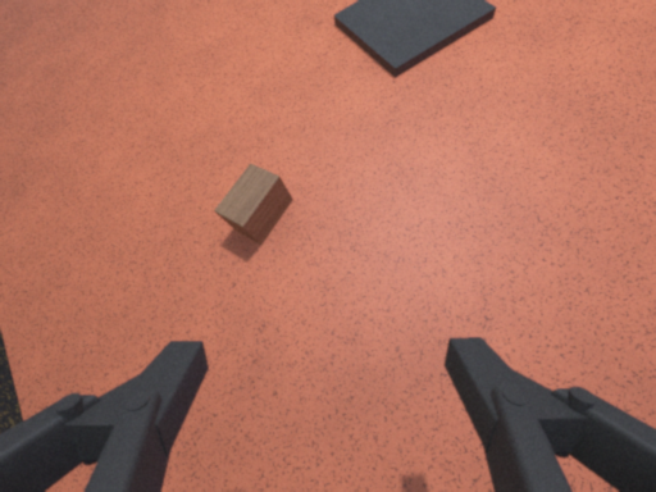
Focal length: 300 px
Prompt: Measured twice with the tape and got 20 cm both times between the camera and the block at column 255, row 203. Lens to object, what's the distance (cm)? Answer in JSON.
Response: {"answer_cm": 20}

